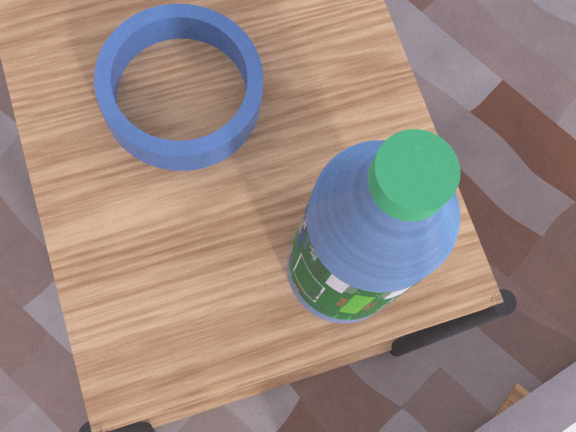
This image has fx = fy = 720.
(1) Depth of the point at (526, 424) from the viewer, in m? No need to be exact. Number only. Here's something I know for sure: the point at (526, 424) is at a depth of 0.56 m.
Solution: 0.56
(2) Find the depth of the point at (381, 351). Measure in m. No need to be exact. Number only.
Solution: 0.65
